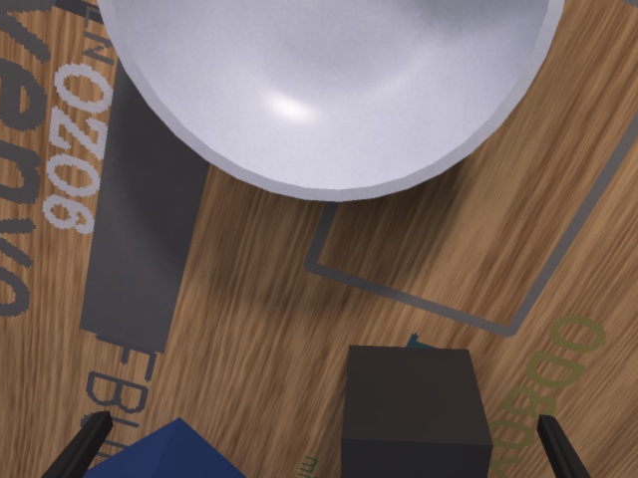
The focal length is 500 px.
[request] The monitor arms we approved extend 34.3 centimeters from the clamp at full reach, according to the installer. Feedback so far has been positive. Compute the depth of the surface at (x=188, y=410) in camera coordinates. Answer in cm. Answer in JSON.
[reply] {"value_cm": 18.7}
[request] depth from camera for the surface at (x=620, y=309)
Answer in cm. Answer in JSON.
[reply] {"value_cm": 15.1}
